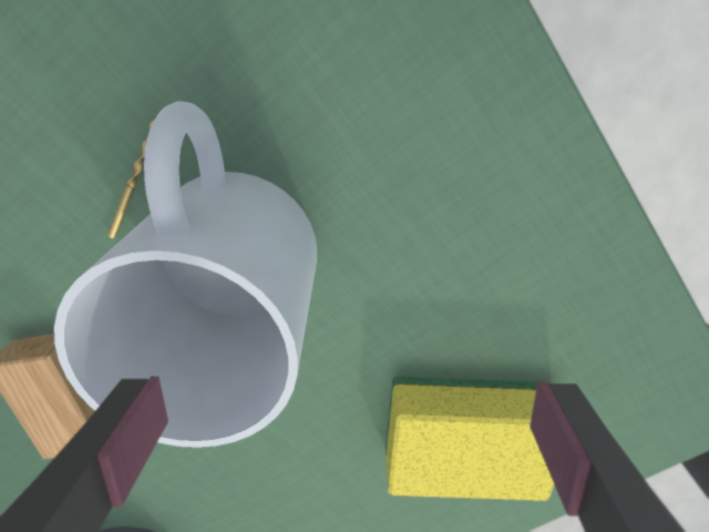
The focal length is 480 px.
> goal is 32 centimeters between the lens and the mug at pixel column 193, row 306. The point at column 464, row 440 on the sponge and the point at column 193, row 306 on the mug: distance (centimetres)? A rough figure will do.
about 16 centimeters
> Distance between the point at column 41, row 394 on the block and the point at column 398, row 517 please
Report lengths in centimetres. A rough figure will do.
about 23 centimeters
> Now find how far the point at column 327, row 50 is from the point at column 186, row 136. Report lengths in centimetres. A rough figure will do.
about 7 centimeters
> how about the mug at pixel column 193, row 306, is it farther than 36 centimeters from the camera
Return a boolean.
false
